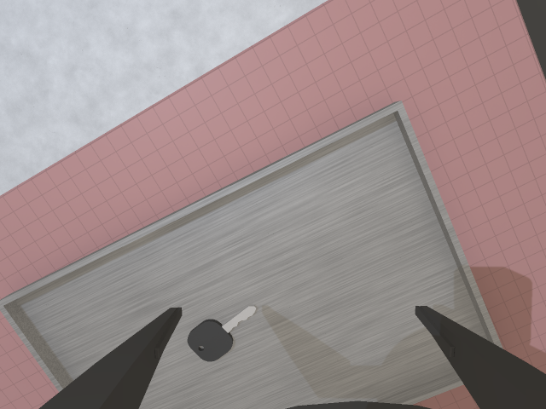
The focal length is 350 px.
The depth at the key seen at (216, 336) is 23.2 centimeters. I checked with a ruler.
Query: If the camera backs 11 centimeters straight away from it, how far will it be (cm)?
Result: 34.2 centimeters
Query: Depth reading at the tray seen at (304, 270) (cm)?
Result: about 22.4 centimeters
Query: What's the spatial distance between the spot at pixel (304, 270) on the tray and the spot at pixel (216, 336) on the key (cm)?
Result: about 7.3 centimeters
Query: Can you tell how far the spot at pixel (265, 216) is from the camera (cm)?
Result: about 21.7 centimeters
